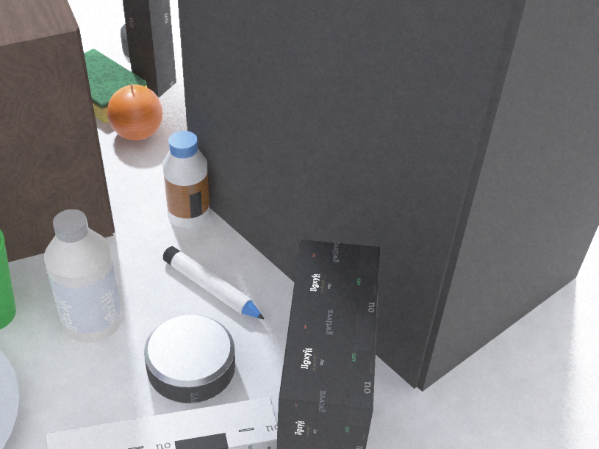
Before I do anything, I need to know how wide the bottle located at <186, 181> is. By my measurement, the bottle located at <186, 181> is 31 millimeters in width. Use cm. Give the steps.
Real size ≈ 3.1 cm, as given
No estimate is needed, so the answer is 3.1 cm.
